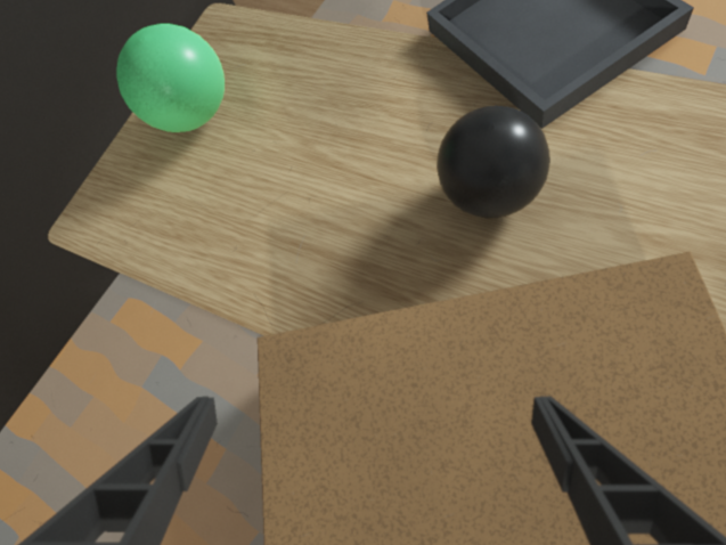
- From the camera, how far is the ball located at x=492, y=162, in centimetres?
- 24.9 cm
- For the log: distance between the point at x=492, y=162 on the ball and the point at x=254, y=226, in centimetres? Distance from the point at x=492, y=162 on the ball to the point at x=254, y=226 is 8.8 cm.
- 8.8 cm
